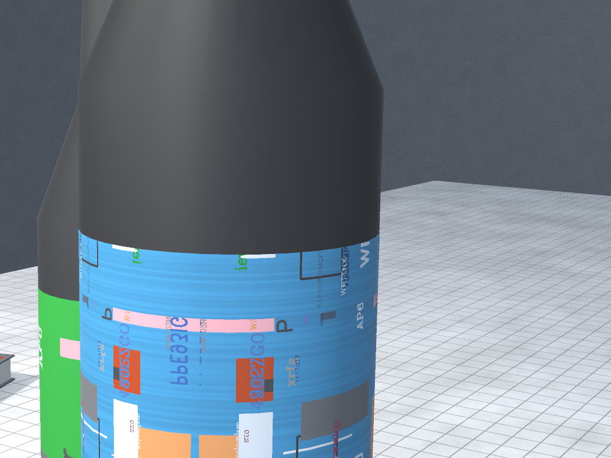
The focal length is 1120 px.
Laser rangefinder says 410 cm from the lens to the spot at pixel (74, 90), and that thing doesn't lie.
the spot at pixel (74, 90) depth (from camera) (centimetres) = 410
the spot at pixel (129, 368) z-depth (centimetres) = 26
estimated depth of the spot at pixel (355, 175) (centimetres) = 26.1
